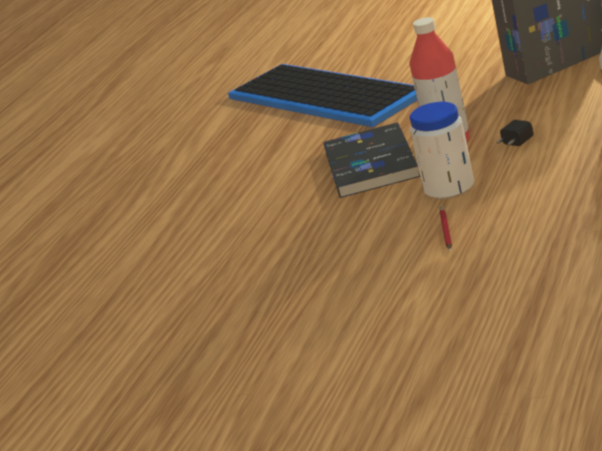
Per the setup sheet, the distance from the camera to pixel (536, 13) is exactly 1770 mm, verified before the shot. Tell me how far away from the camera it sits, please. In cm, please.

From what you told me, 177 cm.

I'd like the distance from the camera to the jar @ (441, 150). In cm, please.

The depth is 152 cm.

